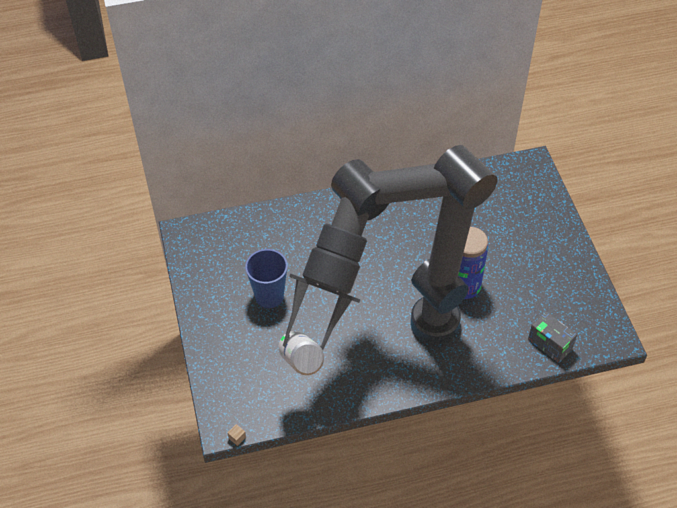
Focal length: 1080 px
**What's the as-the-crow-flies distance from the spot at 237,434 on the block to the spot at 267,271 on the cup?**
~1.1 ft

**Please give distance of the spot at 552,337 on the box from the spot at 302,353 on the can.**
~1.6 ft

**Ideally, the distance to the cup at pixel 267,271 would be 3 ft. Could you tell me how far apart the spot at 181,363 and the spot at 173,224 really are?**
roughly 2.3 ft

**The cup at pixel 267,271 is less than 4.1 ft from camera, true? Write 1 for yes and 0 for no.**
0

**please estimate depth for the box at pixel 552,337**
6.2 ft from the camera.

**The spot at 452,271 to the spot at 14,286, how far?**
It's about 4.9 ft.

